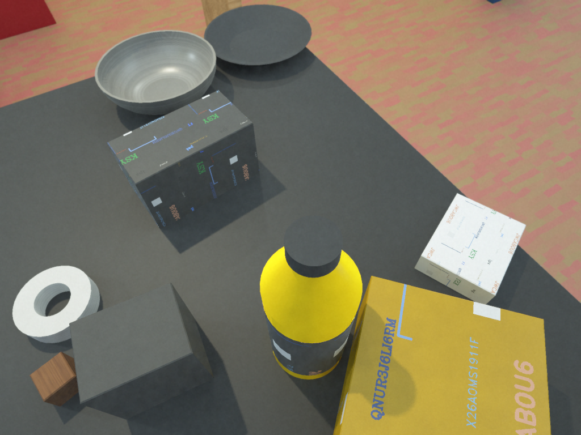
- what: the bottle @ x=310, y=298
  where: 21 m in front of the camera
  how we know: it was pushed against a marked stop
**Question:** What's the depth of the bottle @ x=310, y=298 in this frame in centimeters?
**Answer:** I think there's been a mix-up: it looks like 21.1 centimeters, not 21 m.

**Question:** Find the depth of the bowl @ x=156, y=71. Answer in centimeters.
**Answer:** 55.3 centimeters

